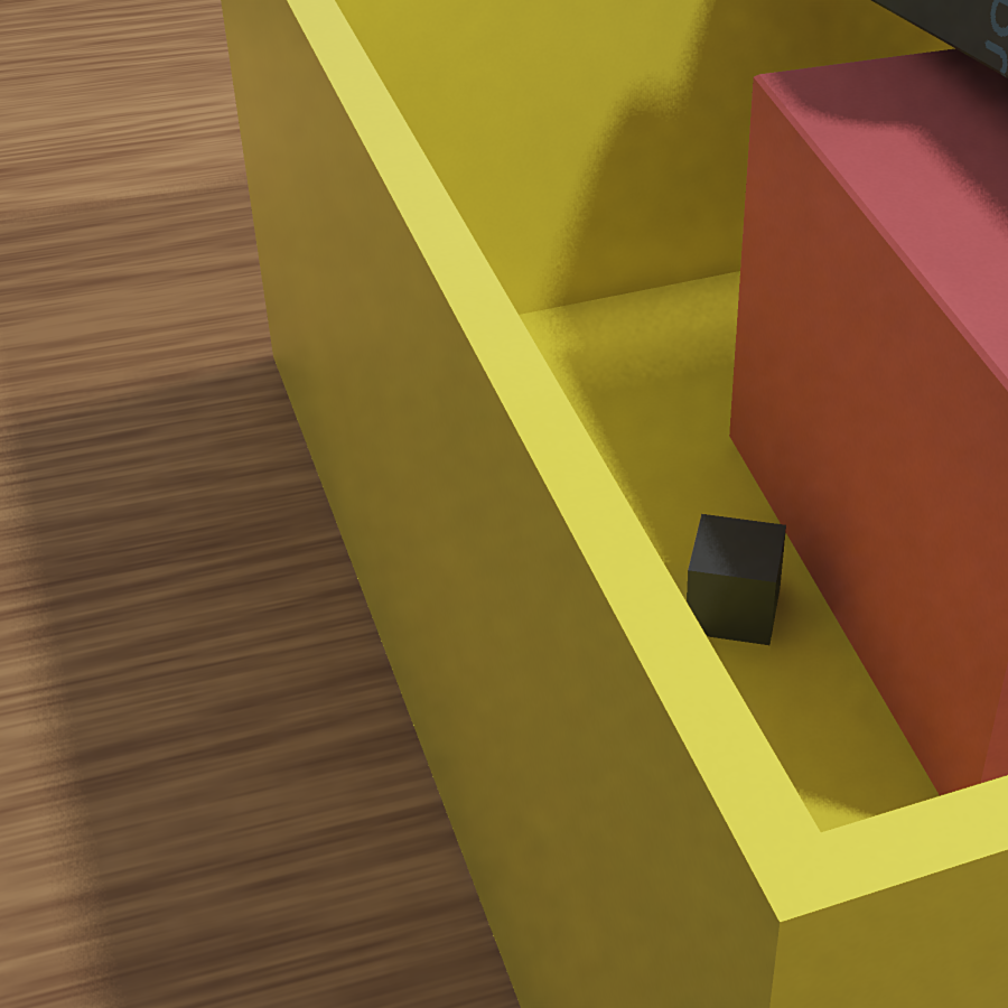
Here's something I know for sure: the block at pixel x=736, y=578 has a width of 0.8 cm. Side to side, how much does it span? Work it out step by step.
Actual size ~ 0.8 cm (as stated)
No estimate is needed, so the answer is 0.8 cm.
